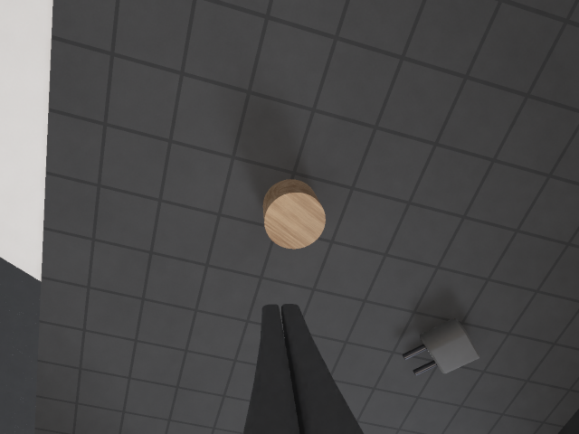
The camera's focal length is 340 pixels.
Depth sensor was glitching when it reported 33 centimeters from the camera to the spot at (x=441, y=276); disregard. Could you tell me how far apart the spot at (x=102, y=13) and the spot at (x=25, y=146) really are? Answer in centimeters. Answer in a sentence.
The vector from the spot at (x=102, y=13) to the spot at (x=25, y=146) has a length of 9.2 centimetres.
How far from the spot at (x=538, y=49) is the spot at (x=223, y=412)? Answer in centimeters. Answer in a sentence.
The segment joining the spot at (x=223, y=412) and the spot at (x=538, y=49) has a length of 33.5 centimetres.
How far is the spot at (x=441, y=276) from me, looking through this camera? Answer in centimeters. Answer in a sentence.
The range from the camera to the spot at (x=441, y=276) is 25.8 centimetres.
